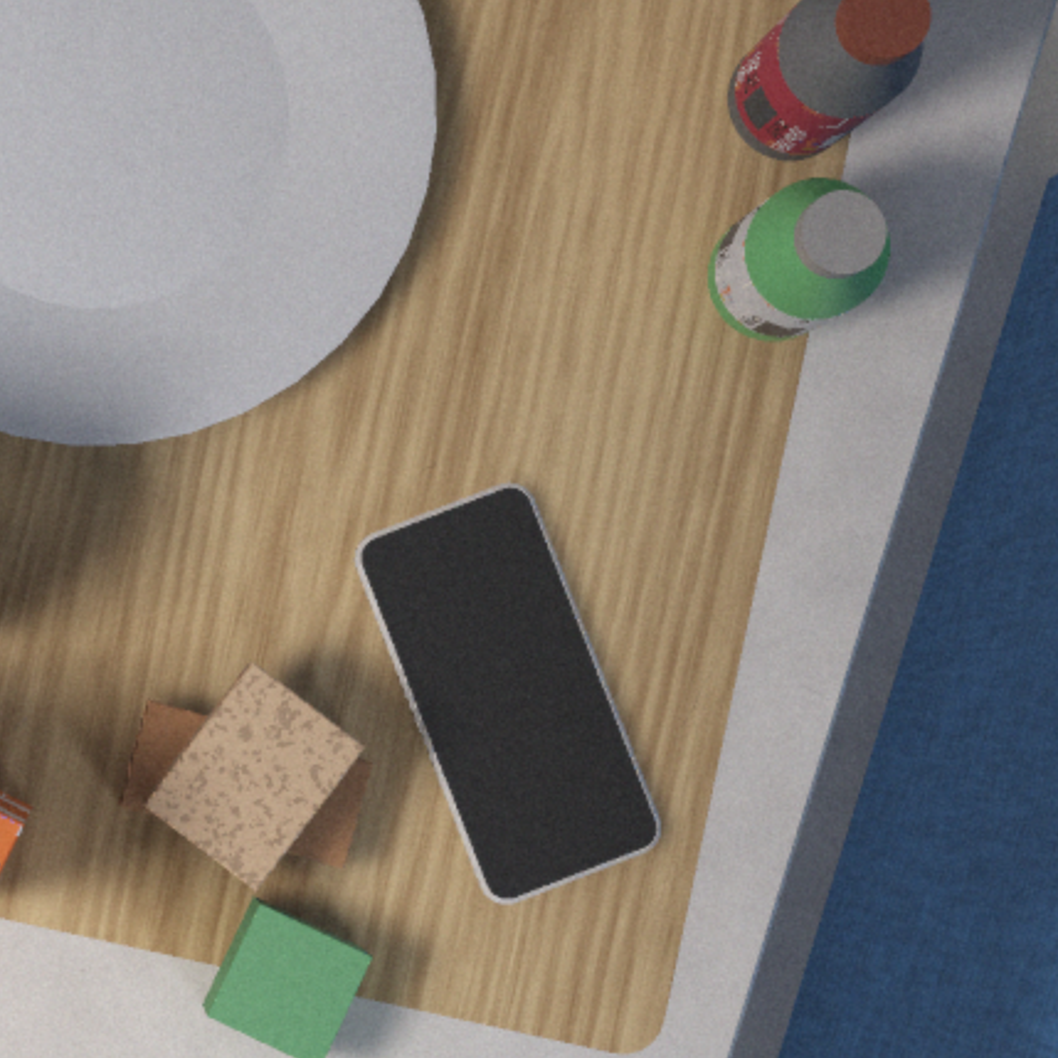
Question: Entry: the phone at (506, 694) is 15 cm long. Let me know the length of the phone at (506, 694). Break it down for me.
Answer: Actual span = 15.0 cm (given)
There's nothing to calculate: the length is 15.0 cm.
